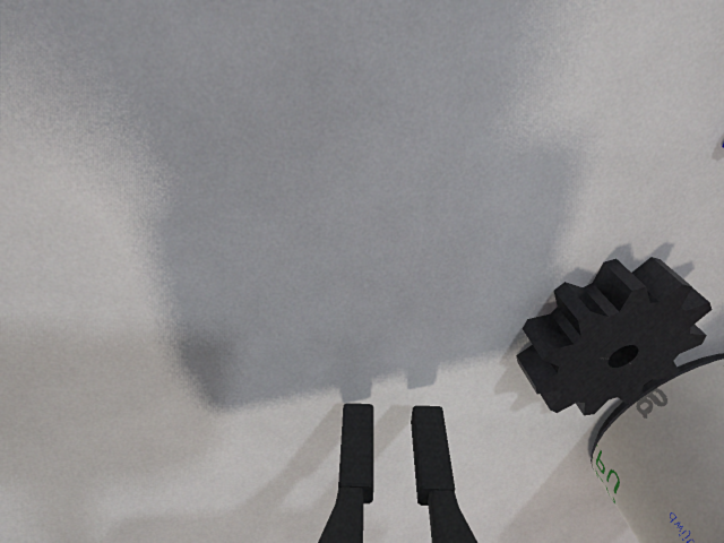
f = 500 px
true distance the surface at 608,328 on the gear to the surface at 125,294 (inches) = 4.5
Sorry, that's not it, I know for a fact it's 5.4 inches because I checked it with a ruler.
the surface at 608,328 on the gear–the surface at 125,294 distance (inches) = 5.4
